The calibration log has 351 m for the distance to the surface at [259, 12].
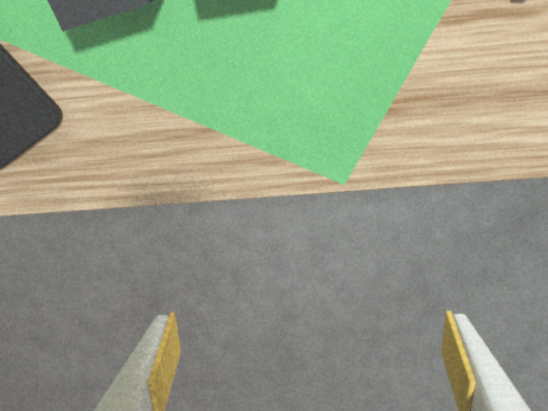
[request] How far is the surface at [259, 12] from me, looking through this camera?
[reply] I think there's been a mix-up: it looks like 351 mm, not 351 m.
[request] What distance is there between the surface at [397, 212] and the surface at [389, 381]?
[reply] 635 mm
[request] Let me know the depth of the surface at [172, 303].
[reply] 1720 mm
